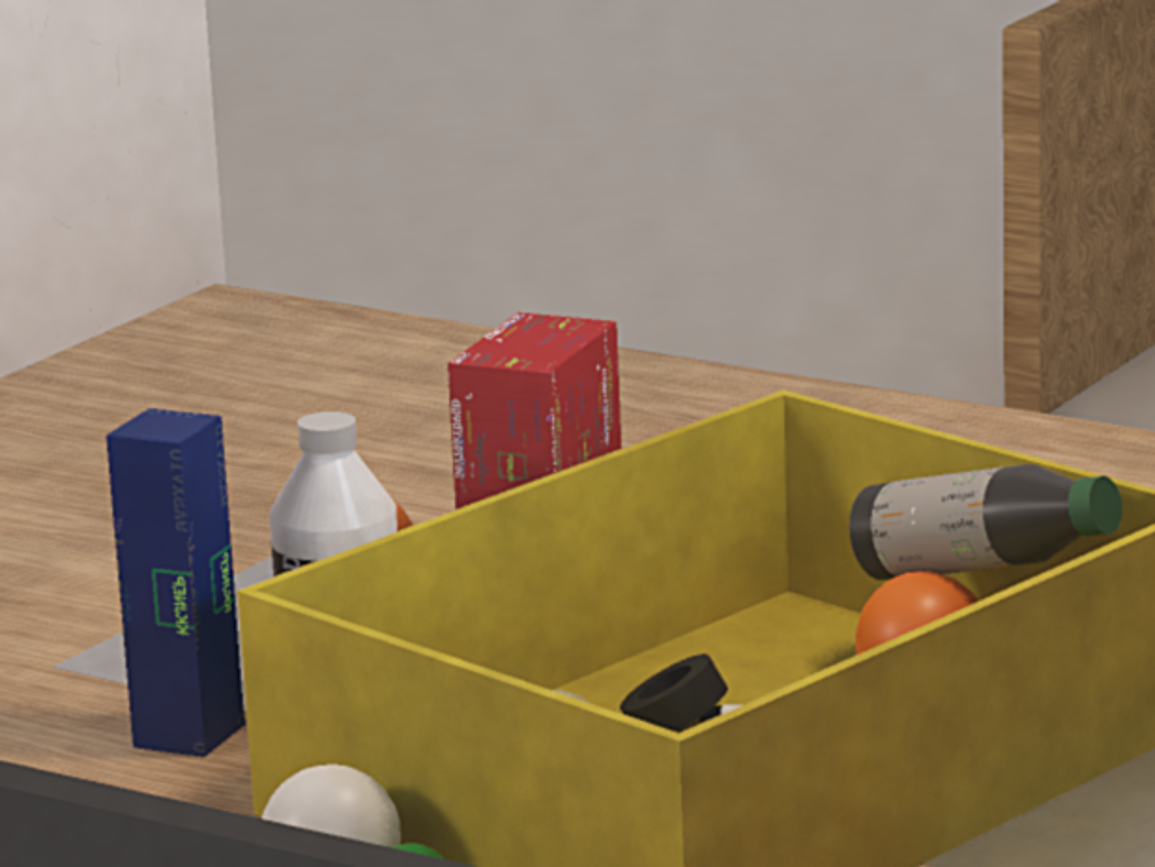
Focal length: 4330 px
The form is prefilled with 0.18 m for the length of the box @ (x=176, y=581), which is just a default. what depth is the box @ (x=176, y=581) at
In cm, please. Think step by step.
Actual size ~ 18.0 cm
Opposite edges: (162, 409), (189, 755)
Size in pixels = sqrt((189 - 162)**2 + (755 - 409)**2) = 347 px
Distance = focal length * actual size / size in pixels = 4330 * 18.0 / 347 = 224.6 cm
